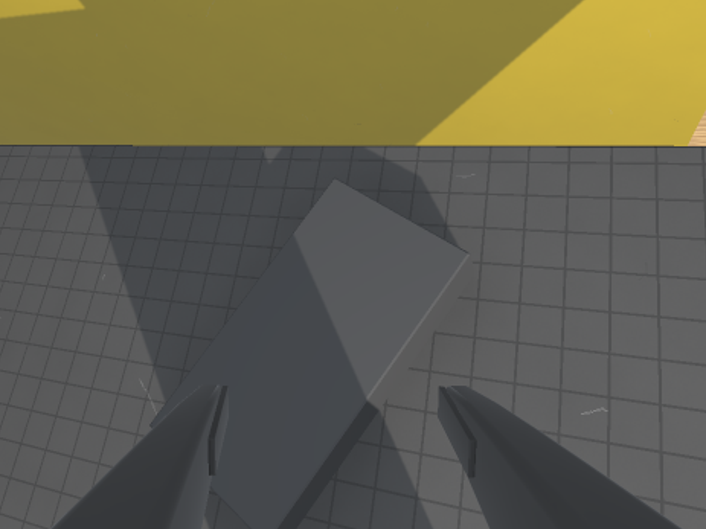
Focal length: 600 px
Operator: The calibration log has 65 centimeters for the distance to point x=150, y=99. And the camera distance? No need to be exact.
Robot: 65 centimeters
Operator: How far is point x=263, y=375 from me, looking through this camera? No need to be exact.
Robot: roughly 21 centimeters
